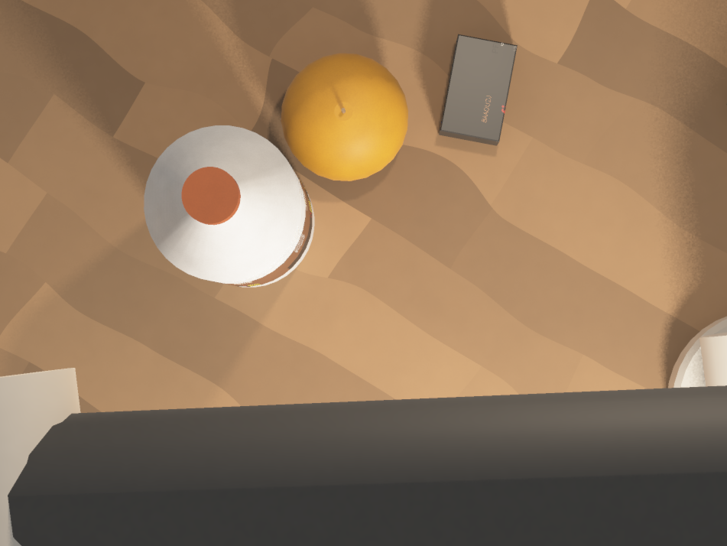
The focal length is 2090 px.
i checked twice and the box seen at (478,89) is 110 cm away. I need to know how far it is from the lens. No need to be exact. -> 110 cm
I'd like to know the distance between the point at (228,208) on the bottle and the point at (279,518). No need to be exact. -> ~28 cm
